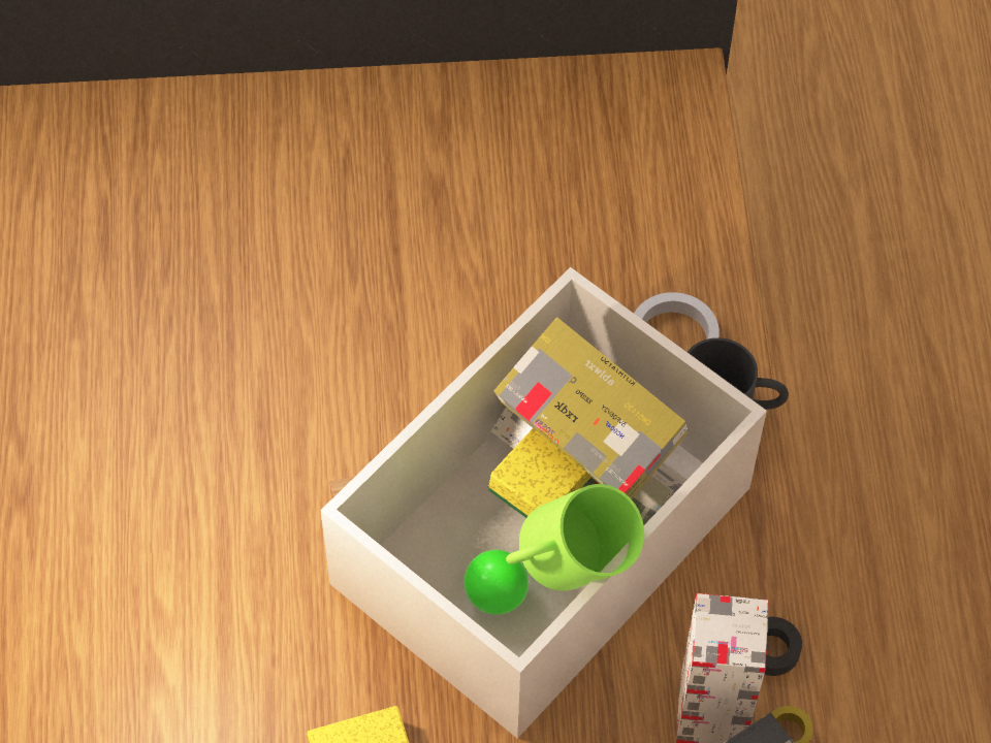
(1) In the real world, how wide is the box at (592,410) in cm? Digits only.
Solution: 10
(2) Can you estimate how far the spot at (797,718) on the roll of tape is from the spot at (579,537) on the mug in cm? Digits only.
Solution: 29
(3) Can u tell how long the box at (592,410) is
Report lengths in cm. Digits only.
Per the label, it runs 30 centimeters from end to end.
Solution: 30
